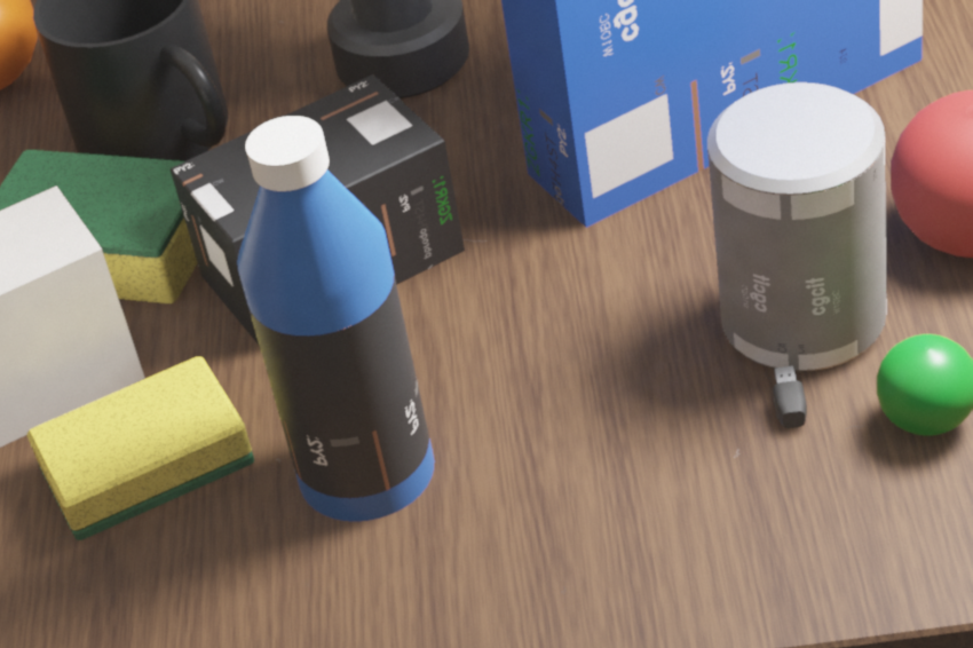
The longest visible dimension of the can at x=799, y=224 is 126 millimetres.
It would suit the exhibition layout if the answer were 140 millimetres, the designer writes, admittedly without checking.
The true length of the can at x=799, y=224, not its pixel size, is 126 millimetres.
